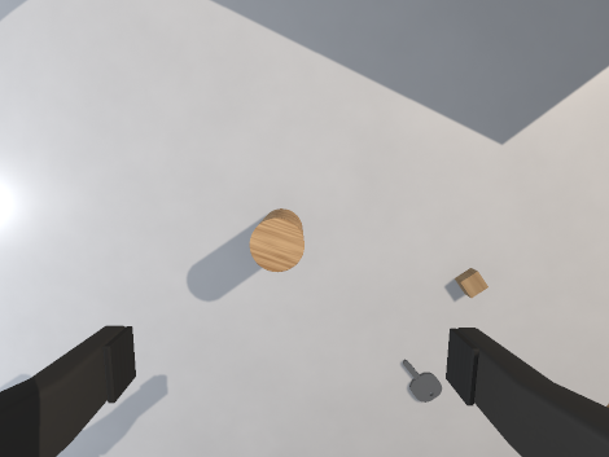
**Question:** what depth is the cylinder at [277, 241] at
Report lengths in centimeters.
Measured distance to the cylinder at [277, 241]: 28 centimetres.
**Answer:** 28 centimetres from the camera.

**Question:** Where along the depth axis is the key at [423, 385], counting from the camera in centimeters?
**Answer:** 40.4 centimetres.

